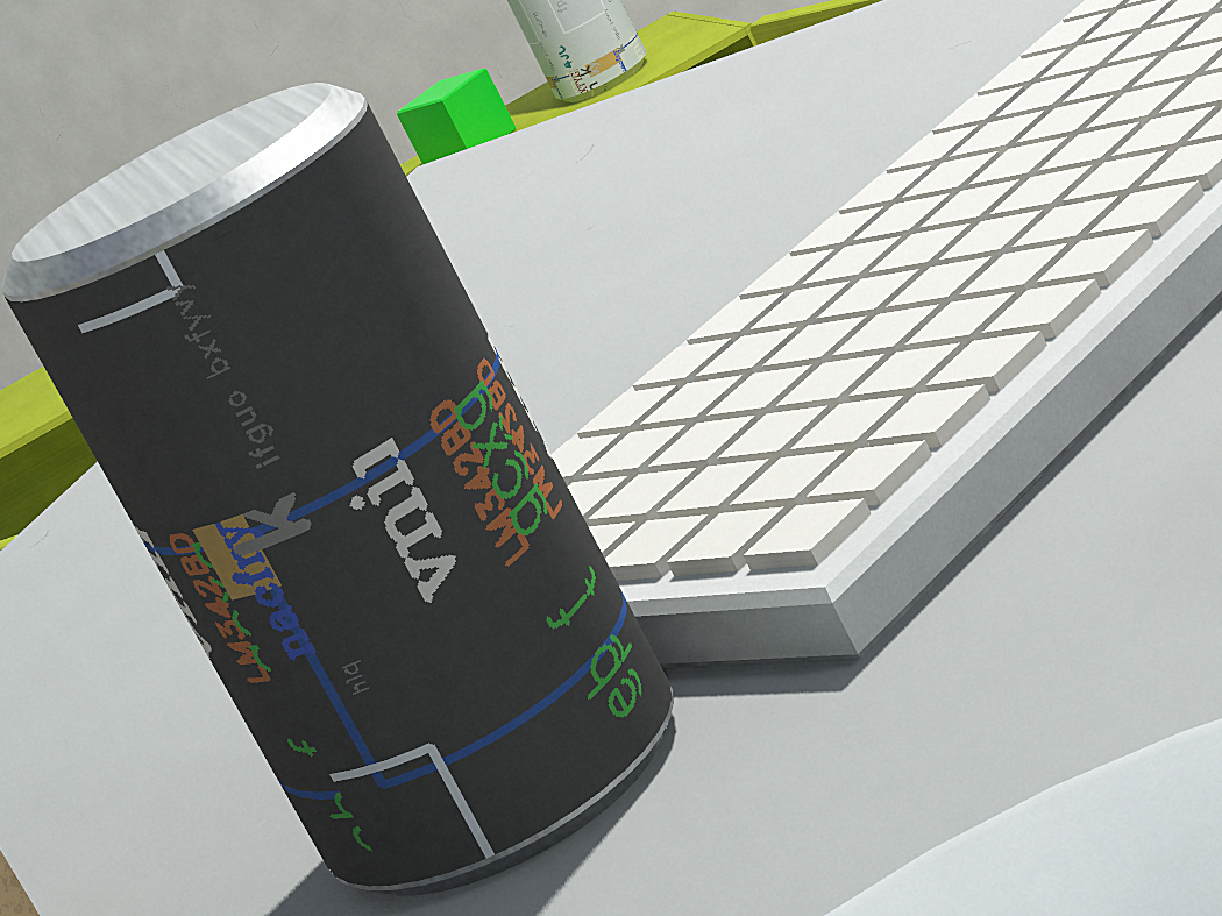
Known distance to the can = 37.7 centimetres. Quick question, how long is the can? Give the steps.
Depth ~ 37.7 cm (as stated)
Edge pixels: (158, 147), (535, 855)
Apparent span = sqrt((535 - 158)**2 + (855 - 147)**2) = 802 px
Focal length ~ 3180 px
True span = depth * apparent span / focal length = 37.7 * 802 / 3180 = 9.5 cm
